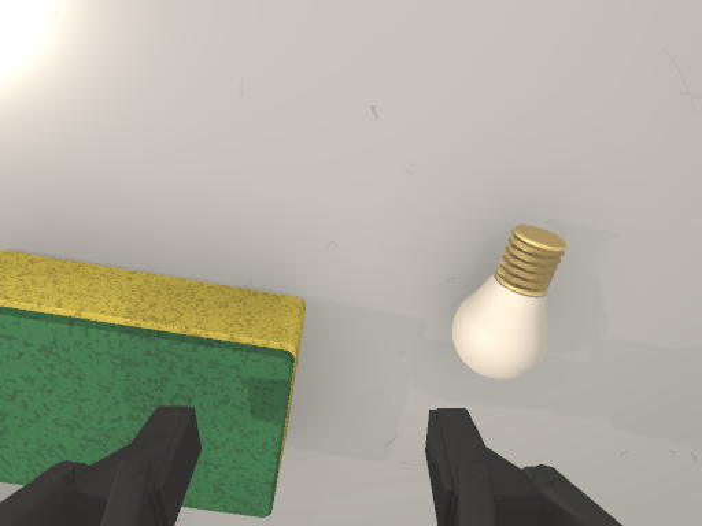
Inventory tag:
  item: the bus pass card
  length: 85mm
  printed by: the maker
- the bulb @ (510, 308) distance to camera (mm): 150
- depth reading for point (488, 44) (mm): 141
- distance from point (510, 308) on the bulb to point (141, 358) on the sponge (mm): 112
